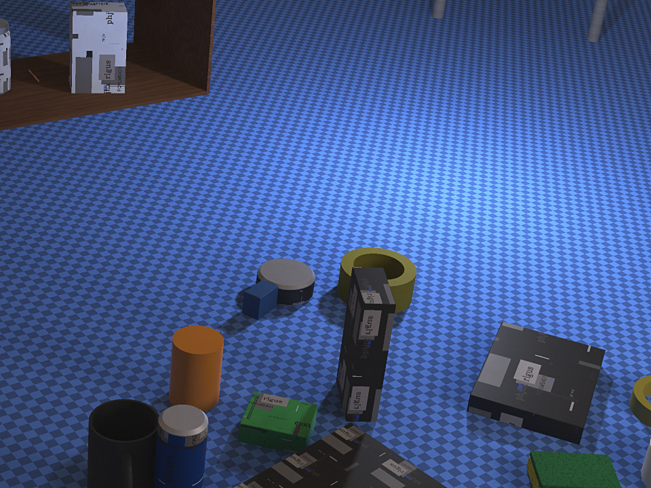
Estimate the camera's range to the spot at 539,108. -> 2.57 m
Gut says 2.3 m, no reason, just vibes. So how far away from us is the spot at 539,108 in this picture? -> 2.57 m
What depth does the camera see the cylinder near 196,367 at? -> 1.51 m
